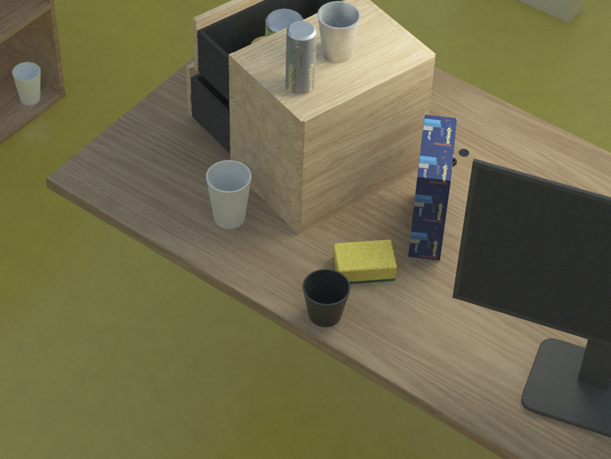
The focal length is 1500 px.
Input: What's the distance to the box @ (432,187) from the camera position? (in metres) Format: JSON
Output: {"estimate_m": 2.71}
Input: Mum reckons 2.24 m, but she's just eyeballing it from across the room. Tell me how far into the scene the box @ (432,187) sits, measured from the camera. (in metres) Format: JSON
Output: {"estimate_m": 2.71}
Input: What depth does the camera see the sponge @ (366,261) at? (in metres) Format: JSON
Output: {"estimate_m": 2.79}
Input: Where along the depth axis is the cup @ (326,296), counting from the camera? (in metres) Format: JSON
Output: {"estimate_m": 2.76}
